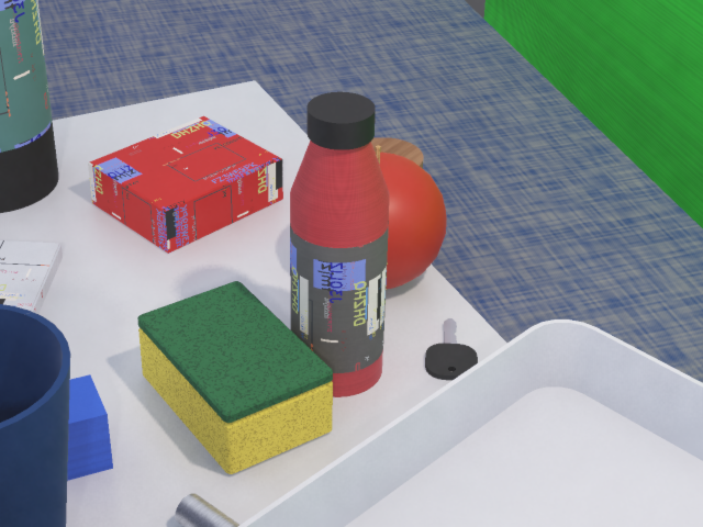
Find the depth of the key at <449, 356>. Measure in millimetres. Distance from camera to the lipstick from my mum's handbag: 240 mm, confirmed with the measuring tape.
Around 661 mm
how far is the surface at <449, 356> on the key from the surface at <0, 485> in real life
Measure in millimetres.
Around 257 mm
